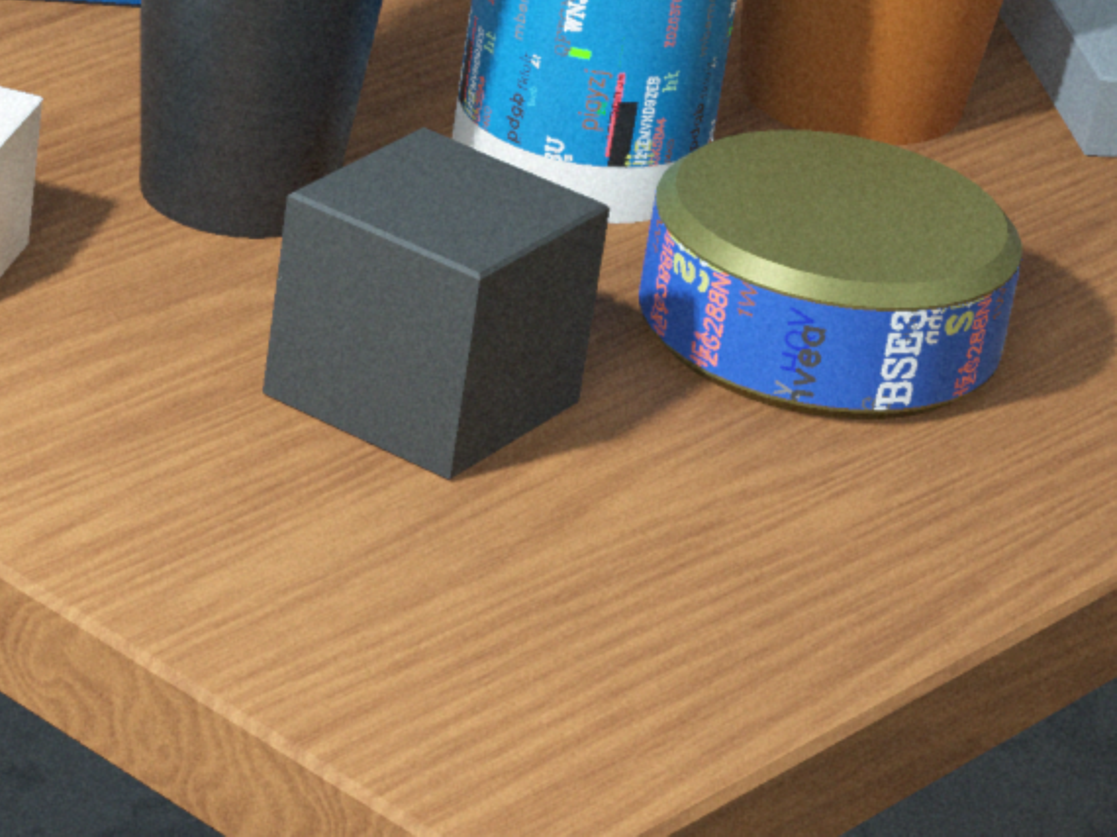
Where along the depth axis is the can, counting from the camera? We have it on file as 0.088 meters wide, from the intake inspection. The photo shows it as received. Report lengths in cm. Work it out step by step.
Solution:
Physical span ≈ 8.8 cm (from the question)
Edges: (646, 244), (1012, 305)
Apparent span = √((1012 - 646)² + (305 - 244)²) = 371 px
Focal length ≈ 4770 px
Distance = focal length · physical span / apparent span = 4770 · 8.8 / 371 = 113.1 cm
